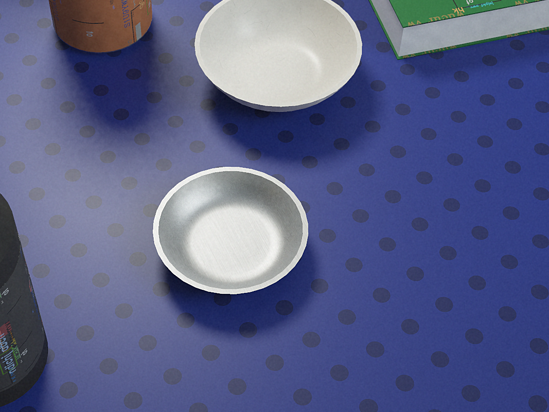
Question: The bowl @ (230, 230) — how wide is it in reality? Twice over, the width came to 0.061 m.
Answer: 0.061 m.

